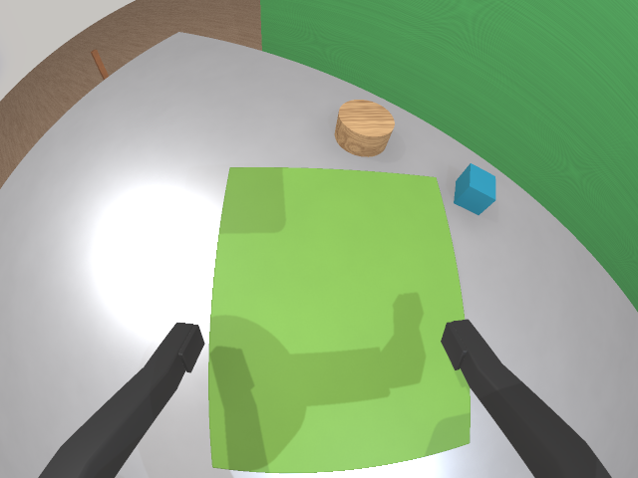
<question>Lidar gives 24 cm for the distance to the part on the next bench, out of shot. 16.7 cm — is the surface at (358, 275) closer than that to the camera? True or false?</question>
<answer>True</answer>
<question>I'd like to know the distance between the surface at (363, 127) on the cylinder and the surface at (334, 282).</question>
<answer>16.4 cm</answer>
